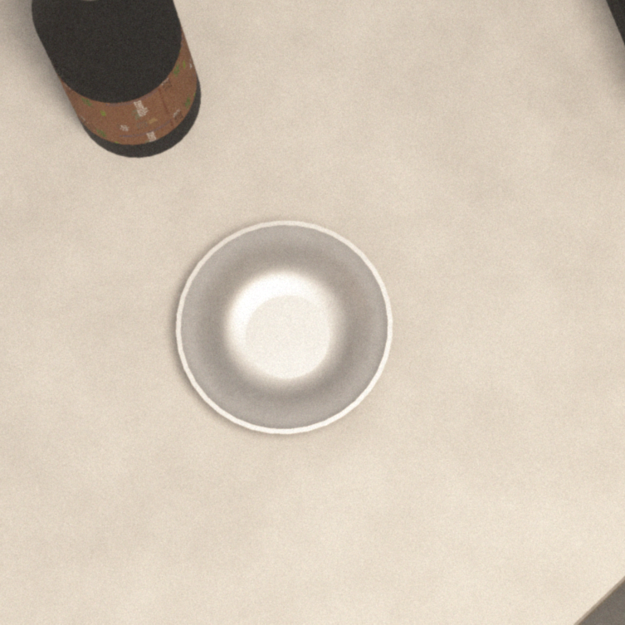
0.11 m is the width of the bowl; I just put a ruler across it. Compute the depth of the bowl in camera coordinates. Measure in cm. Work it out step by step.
Real size ≈ 11.0 cm (given)
Endpoints: (176, 327), (392, 327)
Size in pixels = 392 - 176 = 216 px
Focal length ≈ 3360 px
Distance = focal length × real size / size in pixels = 3360 × 11.0 / 216 = 171.1 cm
